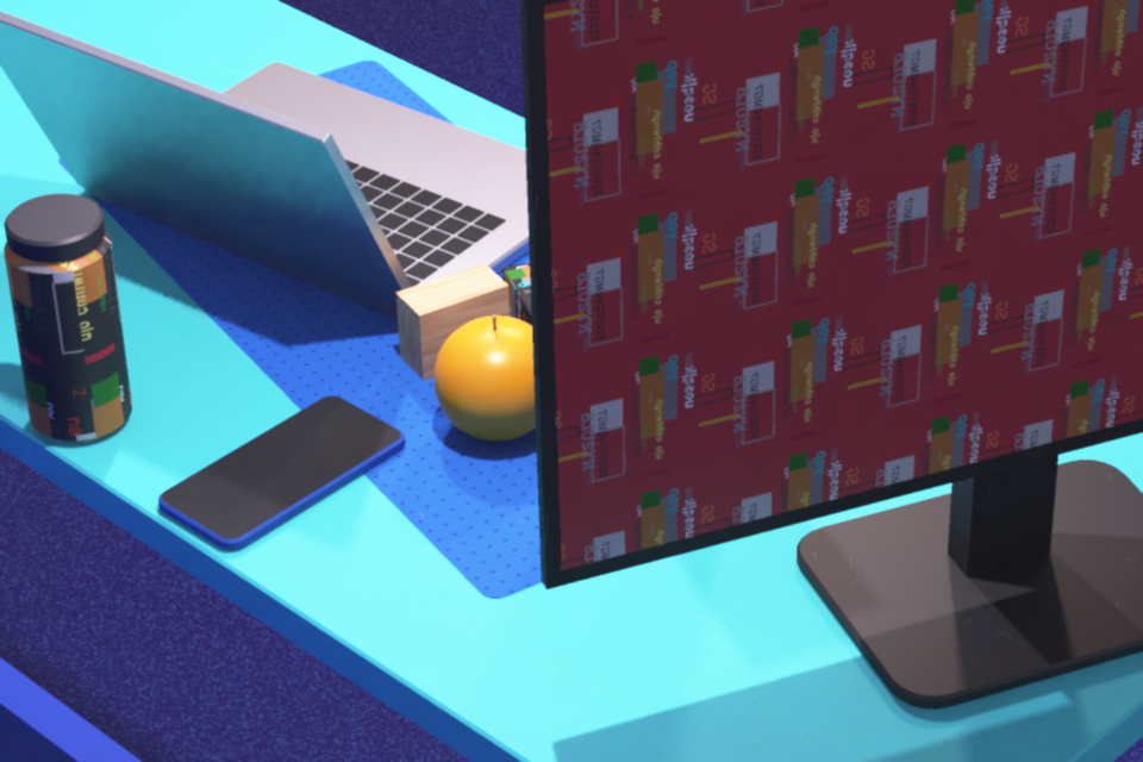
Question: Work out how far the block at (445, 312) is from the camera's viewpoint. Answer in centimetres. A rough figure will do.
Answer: 194

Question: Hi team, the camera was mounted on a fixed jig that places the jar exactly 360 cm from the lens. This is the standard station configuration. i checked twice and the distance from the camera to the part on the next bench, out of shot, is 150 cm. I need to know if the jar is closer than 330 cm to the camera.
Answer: nope

